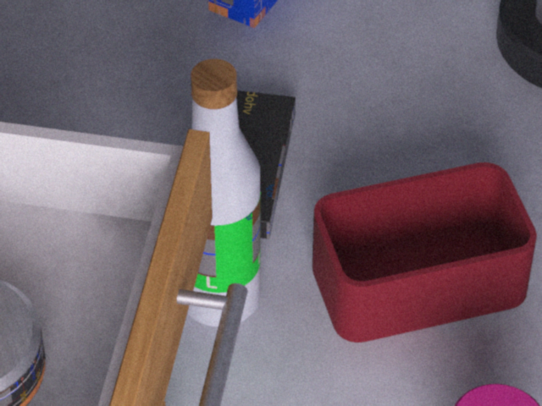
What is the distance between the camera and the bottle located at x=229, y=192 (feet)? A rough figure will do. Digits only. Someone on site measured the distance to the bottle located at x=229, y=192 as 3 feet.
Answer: 3
